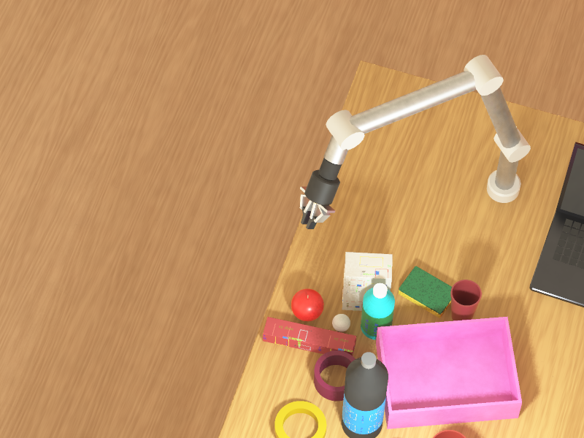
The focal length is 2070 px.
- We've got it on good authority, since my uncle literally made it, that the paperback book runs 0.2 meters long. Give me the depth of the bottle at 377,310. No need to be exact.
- approx. 4.4 meters
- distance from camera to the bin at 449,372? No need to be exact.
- approx. 4.5 meters
